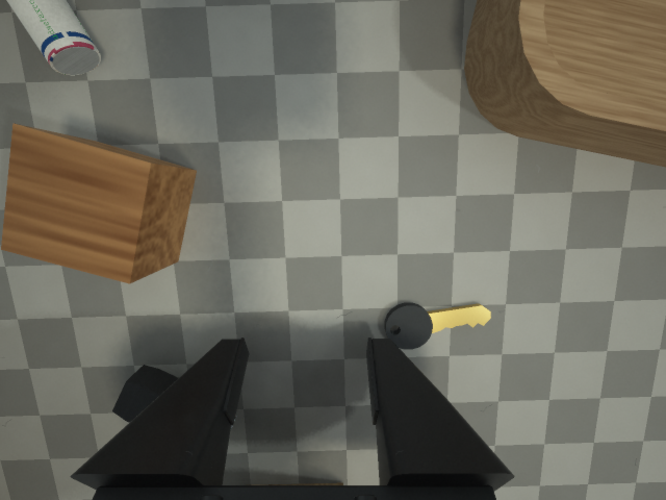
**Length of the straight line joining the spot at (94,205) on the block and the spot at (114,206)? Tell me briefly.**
About 0.6 cm, straight-line.

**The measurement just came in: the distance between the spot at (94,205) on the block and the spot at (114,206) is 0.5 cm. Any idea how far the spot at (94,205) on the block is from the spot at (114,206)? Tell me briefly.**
0.5 cm

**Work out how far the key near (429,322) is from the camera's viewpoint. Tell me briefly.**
10.5 cm from the camera.

